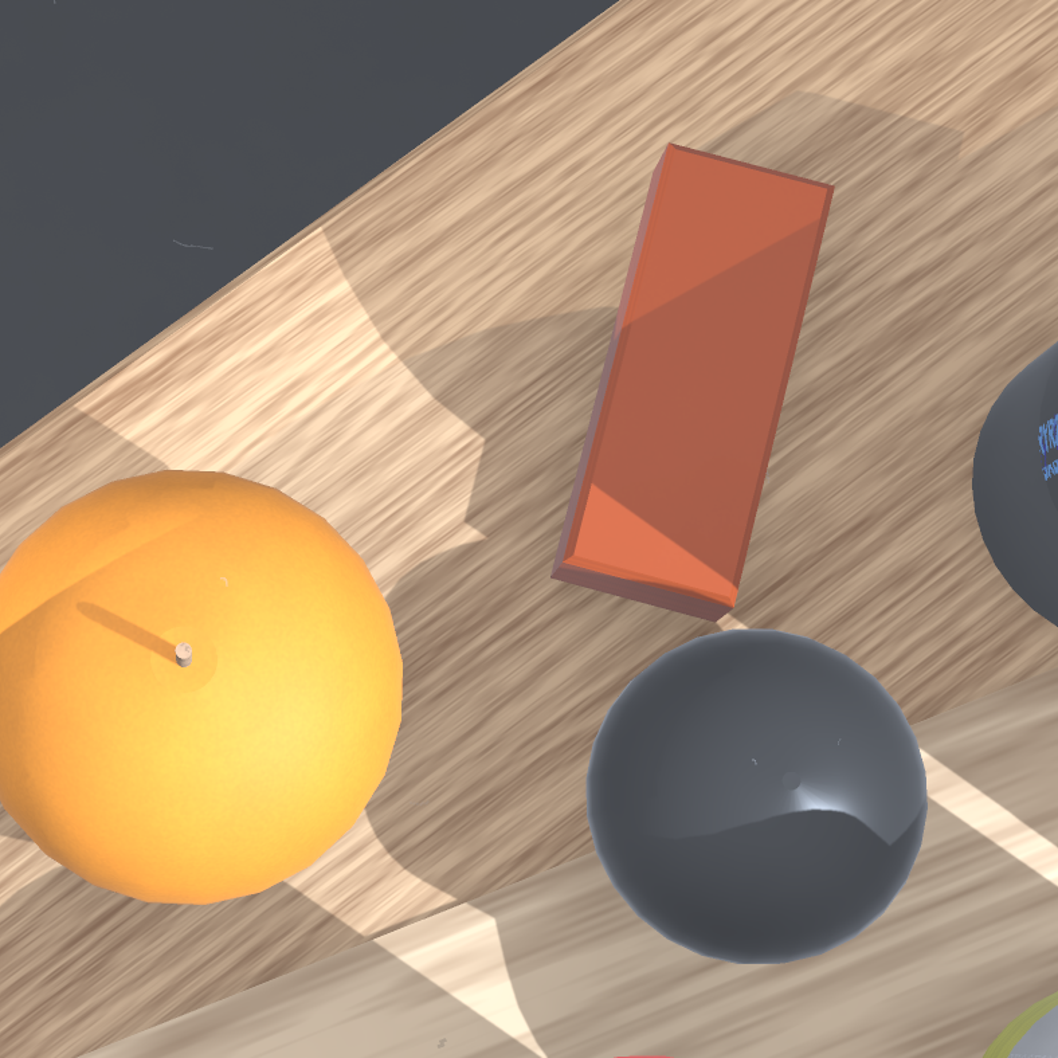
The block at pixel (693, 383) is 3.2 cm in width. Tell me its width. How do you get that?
Physical size ≈ 3.2 cm (given)
There's nothing to calculate: the width is 3.2 cm.
